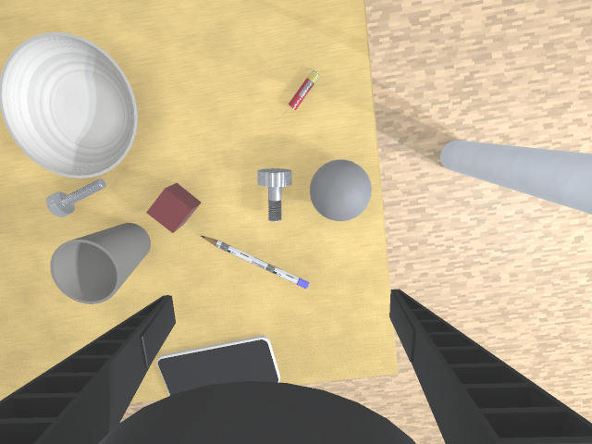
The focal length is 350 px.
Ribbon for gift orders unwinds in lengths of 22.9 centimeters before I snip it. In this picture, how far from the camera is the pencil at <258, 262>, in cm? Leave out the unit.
42.7

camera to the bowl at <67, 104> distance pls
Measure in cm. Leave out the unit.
38.7

